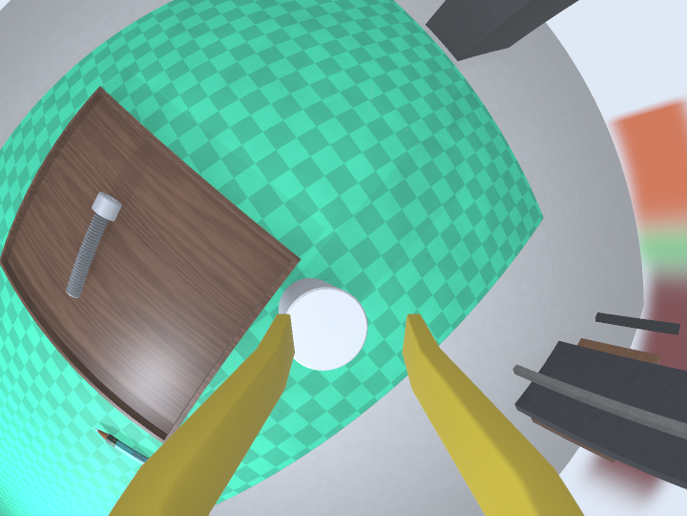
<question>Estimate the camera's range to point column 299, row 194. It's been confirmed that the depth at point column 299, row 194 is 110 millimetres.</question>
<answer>110 millimetres.</answer>
